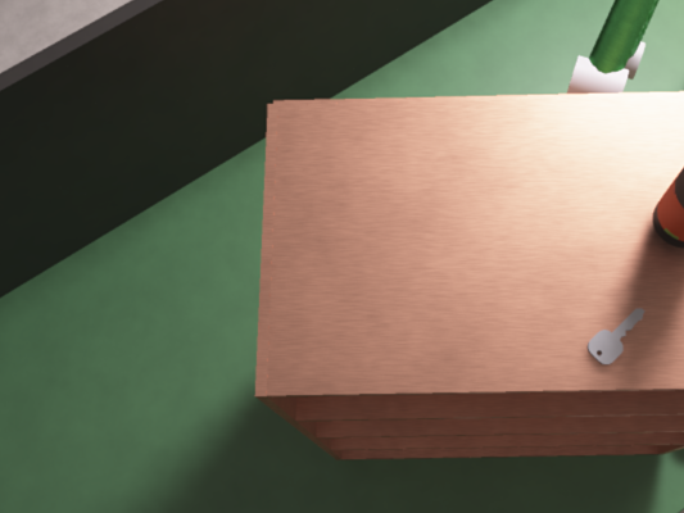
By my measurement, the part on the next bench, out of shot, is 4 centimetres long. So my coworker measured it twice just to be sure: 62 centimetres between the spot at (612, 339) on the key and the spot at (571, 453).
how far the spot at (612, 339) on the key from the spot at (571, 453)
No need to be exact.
62 centimetres.
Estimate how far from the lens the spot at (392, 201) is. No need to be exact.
About 67 centimetres.
